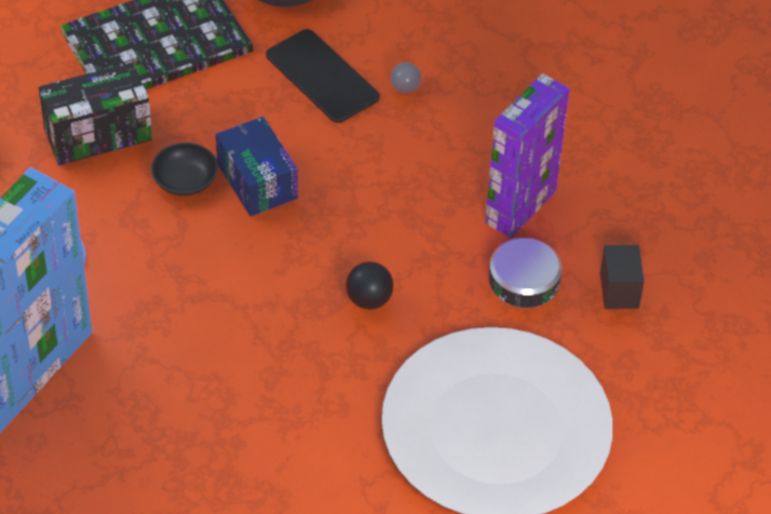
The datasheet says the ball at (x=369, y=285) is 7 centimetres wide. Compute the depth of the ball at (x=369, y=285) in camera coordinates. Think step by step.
Actual size ≈ 7.0 cm (as stated)
Opposite edges: (353, 268), (385, 301)
Size in the image = √((385 − 353)² + (301 − 268)²) = 46 px
Focal length ≈ 2220 px
Depth = focal length × actual size ÷ size in the image = 2220 × 7.0 ÷ 46 = 337.8 cm
